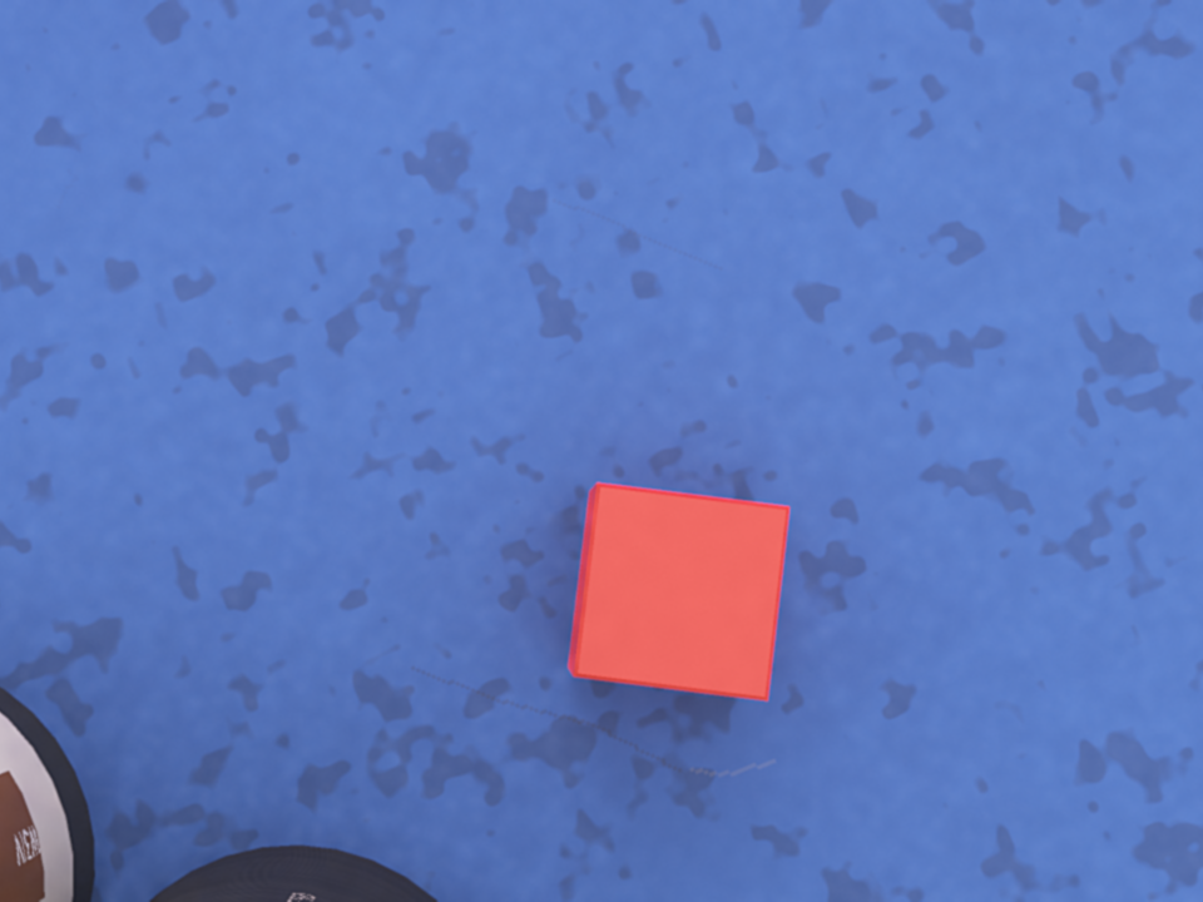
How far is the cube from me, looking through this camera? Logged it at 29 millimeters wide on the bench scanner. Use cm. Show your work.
Real size ≈ 2.9 cm (your figure)
Endpoints: (579, 579), (778, 603)
Size in the image = √((778 − 579)² + (603 − 579)²) = 200 px
Focal length ≈ 1810 px
Distance from the camera = focal length × real size ÷ size in the image = 1810 × 2.9 ÷ 200 = 26.2 cm
